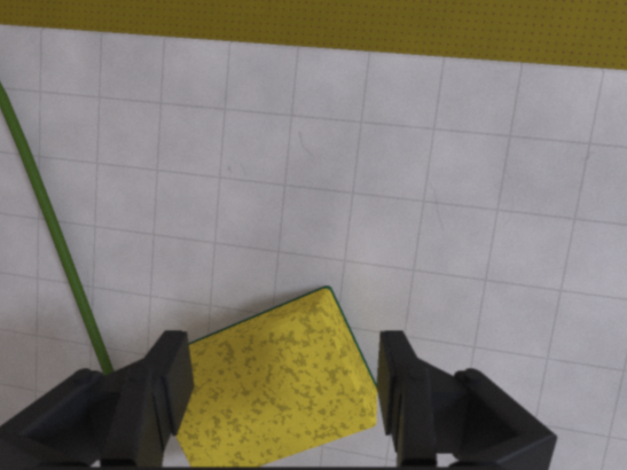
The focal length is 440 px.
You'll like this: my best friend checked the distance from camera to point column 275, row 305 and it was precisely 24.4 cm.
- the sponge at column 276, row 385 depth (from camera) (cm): 21
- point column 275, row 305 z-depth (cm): 24.4
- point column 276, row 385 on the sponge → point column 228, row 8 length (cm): 88.5
